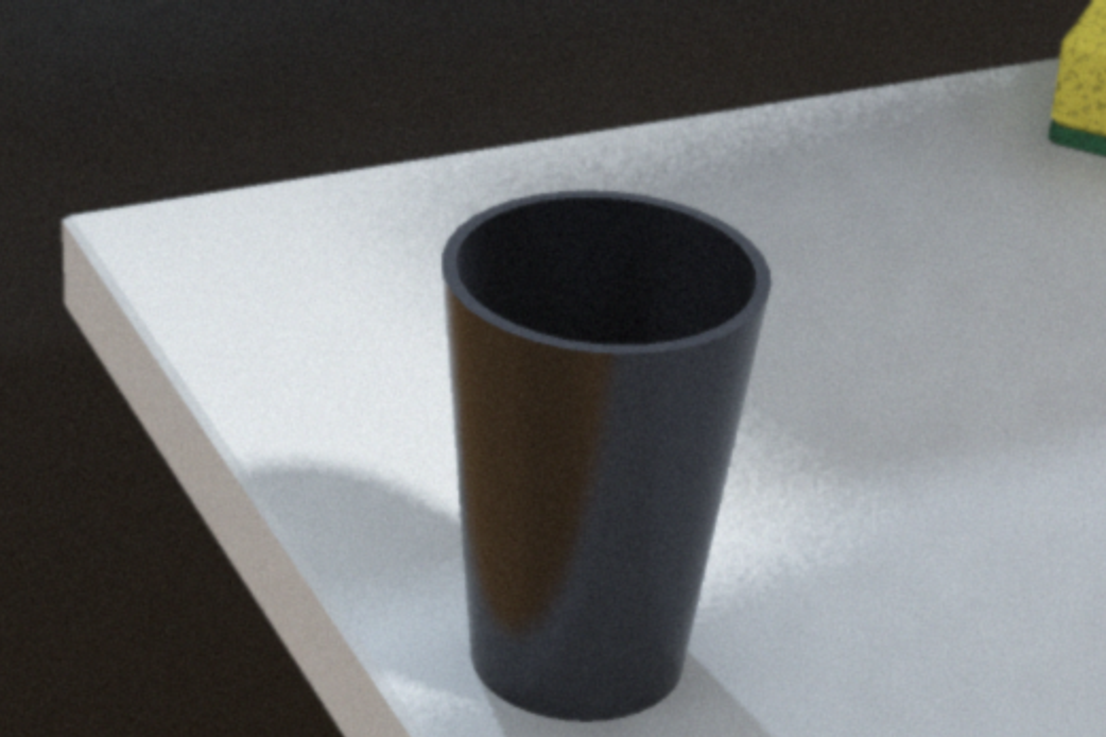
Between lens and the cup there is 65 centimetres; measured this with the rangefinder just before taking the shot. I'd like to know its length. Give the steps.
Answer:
Depth = 65.0 cm, as given
Edges: (606, 192), (606, 718)
Apparent size = 718 - 192 = 526 px
Focal length ≈ 3120 px
Actual size = depth × apparent size / focal length = 65.0 × 526 / 3120 = 11.0 cm
